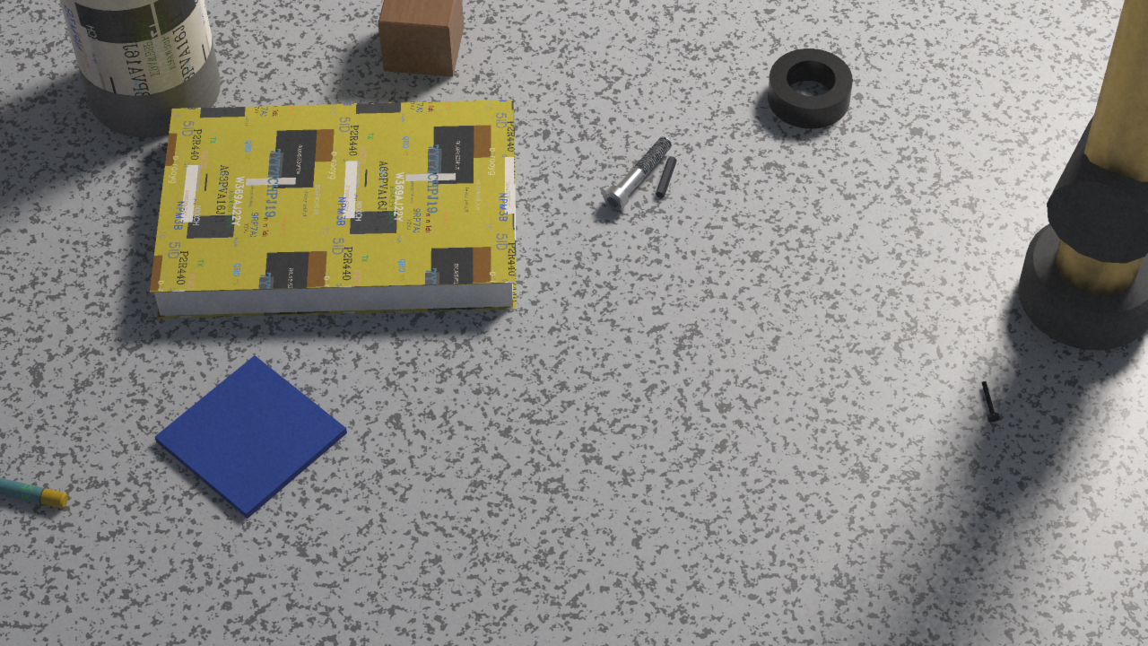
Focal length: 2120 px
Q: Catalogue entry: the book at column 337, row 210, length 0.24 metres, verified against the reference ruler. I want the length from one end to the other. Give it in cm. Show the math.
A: Real size ~ 24.0 cm (given)
No estimate is needed, so the answer is 24.0 cm.
